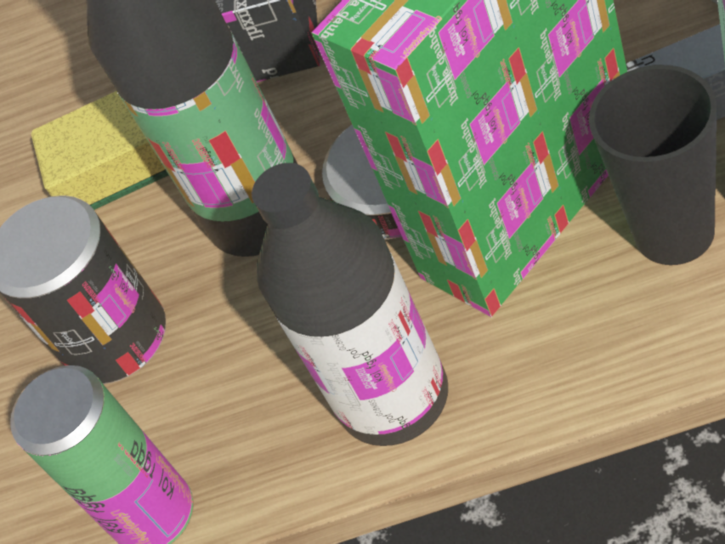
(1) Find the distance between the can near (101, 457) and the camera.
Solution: 741mm
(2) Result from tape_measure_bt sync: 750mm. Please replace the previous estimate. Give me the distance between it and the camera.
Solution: 750mm
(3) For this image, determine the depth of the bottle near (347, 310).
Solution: 722mm
